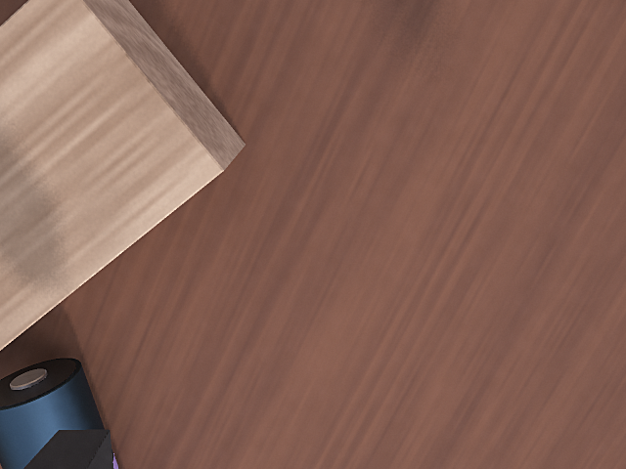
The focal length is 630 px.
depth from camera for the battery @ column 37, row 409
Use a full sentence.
The distance from the camera to the battery @ column 37, row 409 is 0.15 meters.

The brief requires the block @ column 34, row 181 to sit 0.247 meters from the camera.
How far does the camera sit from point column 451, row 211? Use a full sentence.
The camera is separated from point column 451, row 211 by 0.164 meters.

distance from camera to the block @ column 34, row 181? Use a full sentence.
Measured from the camera, the block @ column 34, row 181 is 0.118 meters away.

